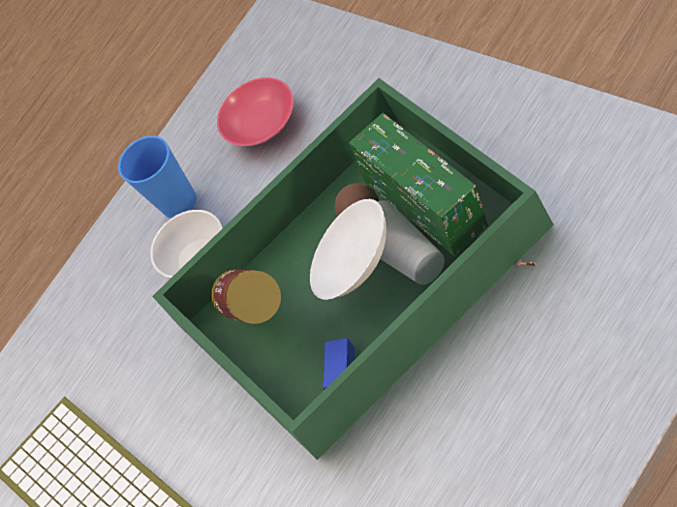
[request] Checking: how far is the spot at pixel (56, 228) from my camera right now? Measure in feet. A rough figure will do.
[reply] 11 feet
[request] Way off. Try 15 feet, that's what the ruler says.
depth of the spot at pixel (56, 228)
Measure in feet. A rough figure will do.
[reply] 15 feet
